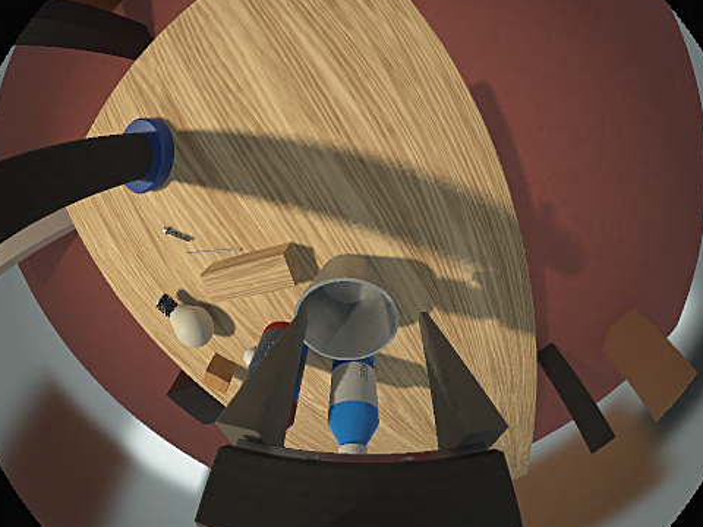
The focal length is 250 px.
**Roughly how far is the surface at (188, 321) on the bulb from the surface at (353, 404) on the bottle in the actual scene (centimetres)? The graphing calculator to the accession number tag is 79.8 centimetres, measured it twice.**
21.8 centimetres

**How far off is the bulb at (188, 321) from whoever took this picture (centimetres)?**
26.1 centimetres

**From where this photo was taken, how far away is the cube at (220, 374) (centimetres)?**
31.6 centimetres

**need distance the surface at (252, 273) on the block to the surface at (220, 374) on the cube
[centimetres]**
19.5 centimetres

